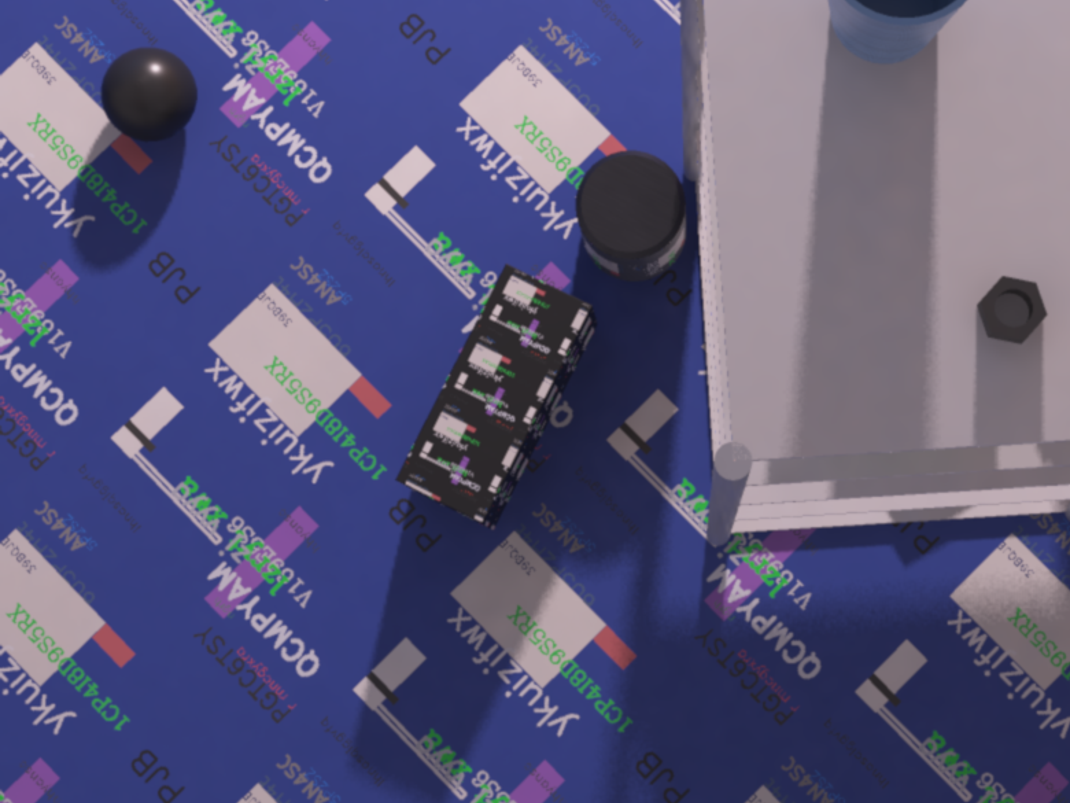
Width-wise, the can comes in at 72 mm.
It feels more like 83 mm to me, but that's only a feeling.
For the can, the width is 72 mm.
